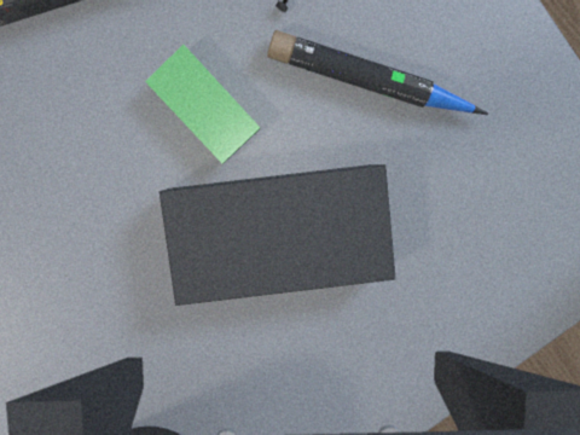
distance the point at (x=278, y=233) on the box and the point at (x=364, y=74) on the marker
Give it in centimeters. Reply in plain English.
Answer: They're about 10 centimeters apart.
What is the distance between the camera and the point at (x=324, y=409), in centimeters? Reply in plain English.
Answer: It's roughly 31 centimeters from the lens.
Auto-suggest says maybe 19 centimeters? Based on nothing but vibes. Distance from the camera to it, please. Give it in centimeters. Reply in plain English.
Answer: That's 31 centimeters.
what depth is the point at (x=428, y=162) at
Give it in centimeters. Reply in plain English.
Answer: Close to 30 centimeters.
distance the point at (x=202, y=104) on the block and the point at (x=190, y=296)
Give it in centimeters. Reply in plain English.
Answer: Around 11 centimeters.
